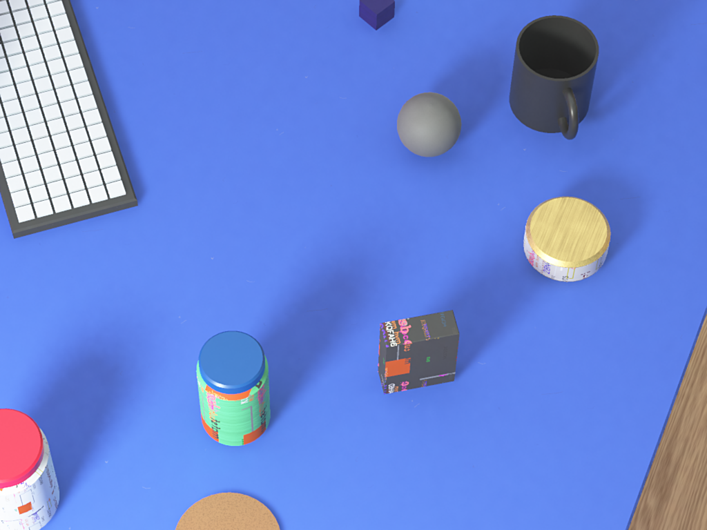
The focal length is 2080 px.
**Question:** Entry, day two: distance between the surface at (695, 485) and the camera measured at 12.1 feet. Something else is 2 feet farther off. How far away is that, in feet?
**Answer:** 14.1 feet

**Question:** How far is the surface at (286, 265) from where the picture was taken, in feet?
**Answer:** 9.1 feet

